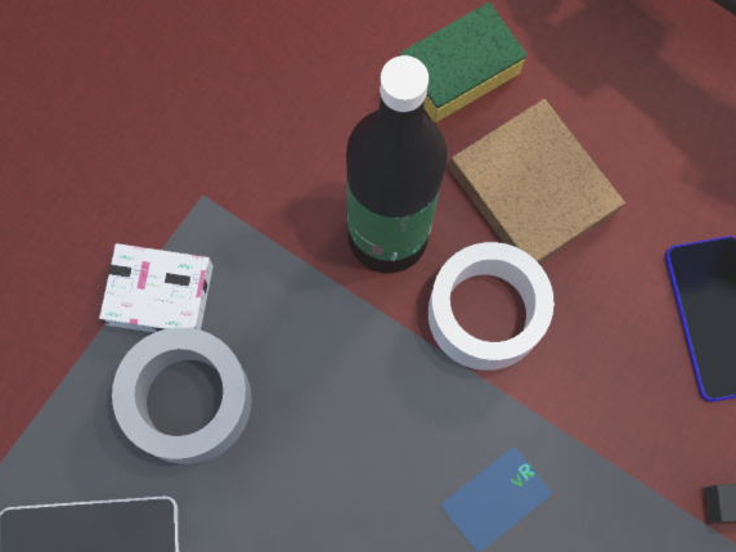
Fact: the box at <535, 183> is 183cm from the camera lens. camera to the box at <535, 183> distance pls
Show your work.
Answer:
Distance ≈ 183.0 cm (from the question)
Answer: 183.0 cm
